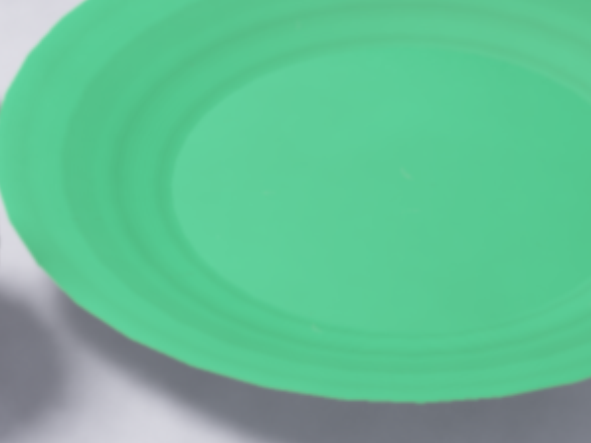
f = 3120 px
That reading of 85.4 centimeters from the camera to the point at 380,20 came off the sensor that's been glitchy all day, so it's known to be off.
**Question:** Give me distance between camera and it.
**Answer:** 99.9 centimeters

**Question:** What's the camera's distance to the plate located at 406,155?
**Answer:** 94.8 centimeters

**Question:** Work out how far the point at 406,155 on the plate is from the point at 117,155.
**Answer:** 8.7 centimeters

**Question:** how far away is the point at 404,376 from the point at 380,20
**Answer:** 18.5 centimeters

